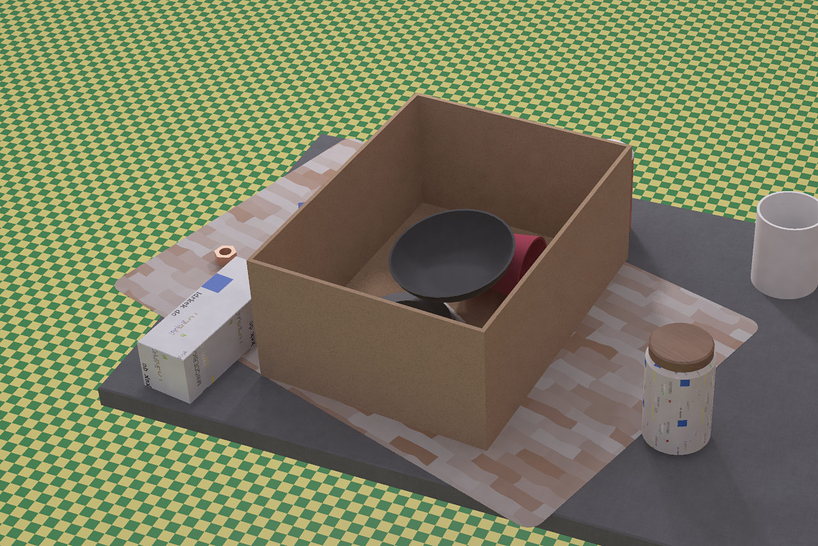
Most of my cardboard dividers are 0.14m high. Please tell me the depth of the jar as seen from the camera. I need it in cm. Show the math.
Physical span: about 7.4 cm
Opposite edges: (643, 387), (713, 390)
Apparent span = sqrt((713 - 643)^2 + (390 - 387)^2) = 70 px
Focal length: about 1730 px
Distance = focal length * physical span / apparent span = 1730 * 7.4 / 70 = 182.9 cm
